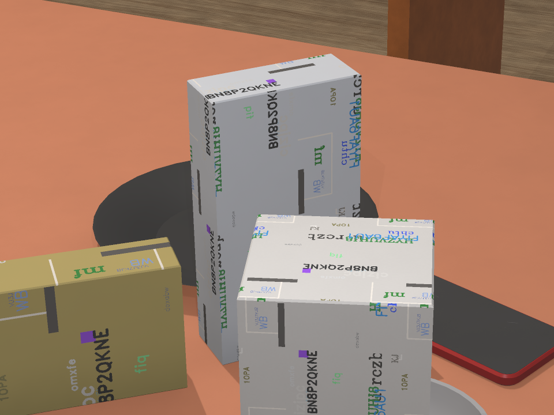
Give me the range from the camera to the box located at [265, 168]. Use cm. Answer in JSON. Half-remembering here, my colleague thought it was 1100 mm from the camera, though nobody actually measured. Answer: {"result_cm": 84.7}
